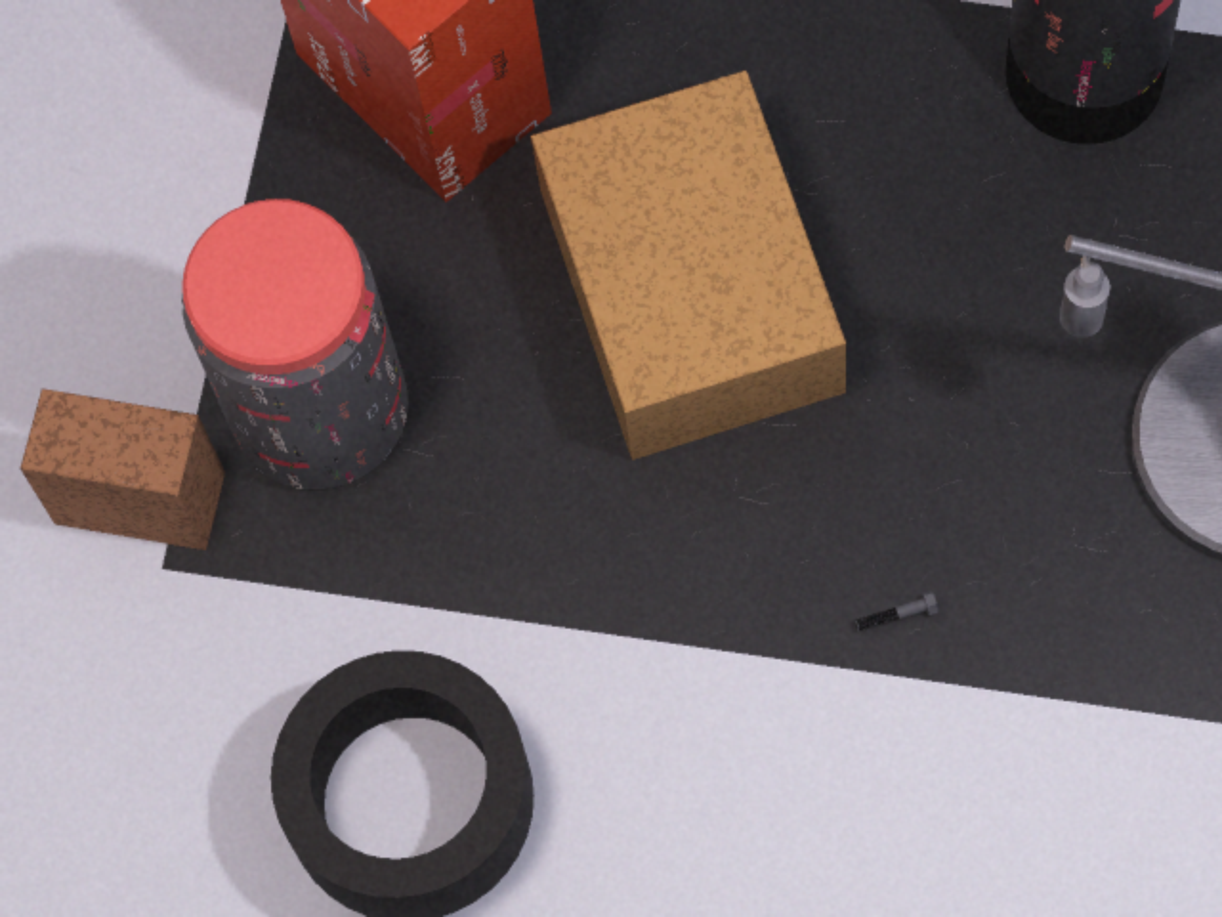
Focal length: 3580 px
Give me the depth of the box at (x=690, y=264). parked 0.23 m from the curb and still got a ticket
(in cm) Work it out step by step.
Real size ≈ 10.6 cm
Edges: (580, 301), (802, 225)
Size in the image = √((802 − 580)² + (301 − 225)²) = 235 px
Distance = focal length × real size ÷ size in the image = 3580 × 10.6 ÷ 235 = 161.5 cm
